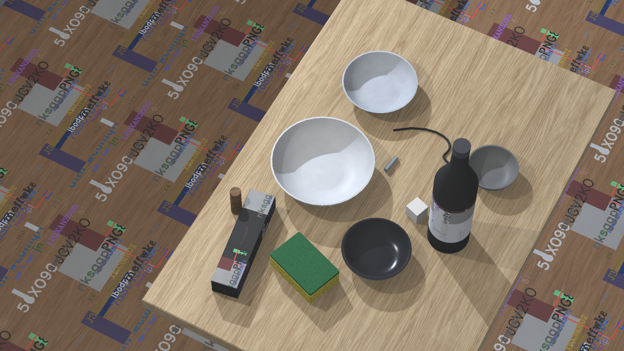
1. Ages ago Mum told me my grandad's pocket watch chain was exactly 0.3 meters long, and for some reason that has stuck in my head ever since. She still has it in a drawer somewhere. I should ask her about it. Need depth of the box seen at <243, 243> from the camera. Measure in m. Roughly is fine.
About 2.9 meters
